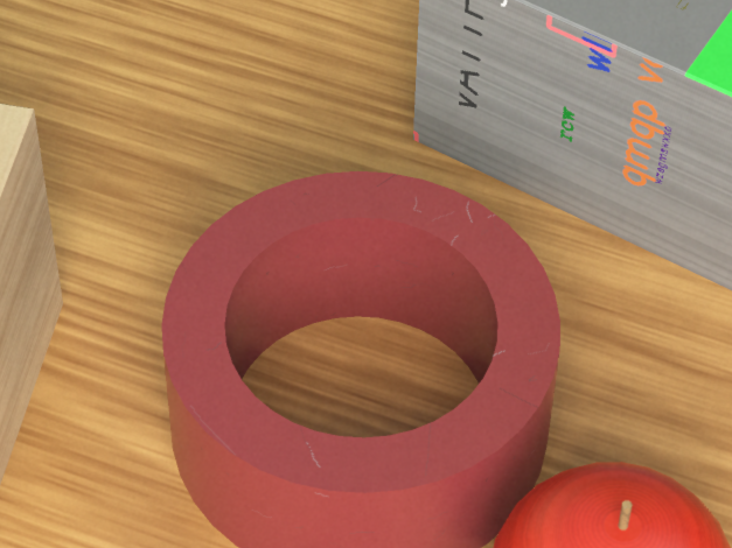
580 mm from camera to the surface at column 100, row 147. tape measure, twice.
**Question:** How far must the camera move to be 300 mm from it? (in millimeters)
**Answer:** 280 mm

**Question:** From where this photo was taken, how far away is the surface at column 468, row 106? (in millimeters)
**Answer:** 561 mm

